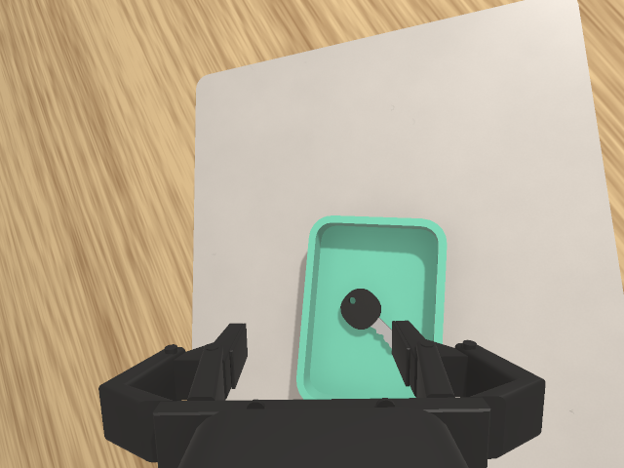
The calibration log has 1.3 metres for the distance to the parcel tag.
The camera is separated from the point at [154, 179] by 0.273 metres.
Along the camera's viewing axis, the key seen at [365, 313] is 0.205 metres out.
